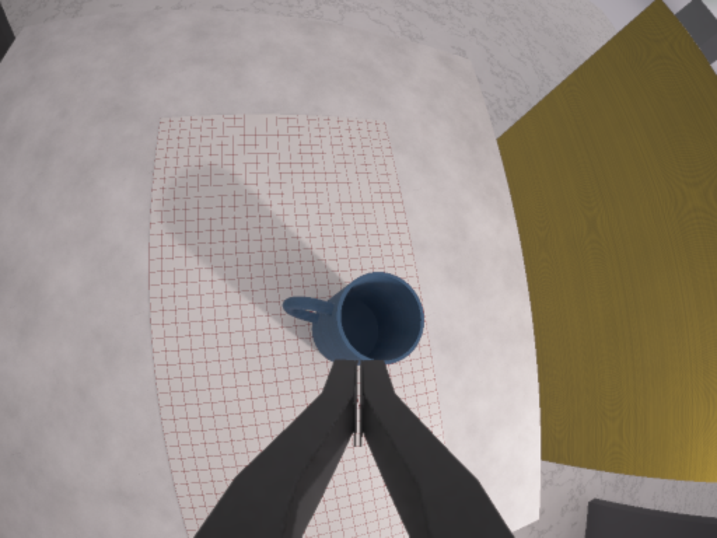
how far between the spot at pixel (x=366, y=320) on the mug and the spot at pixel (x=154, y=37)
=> approx. 48.8 cm
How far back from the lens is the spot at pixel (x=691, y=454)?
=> approx. 32.2 cm
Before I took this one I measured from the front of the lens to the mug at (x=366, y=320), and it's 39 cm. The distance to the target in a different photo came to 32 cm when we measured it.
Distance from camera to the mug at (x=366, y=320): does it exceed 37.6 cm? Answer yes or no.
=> yes
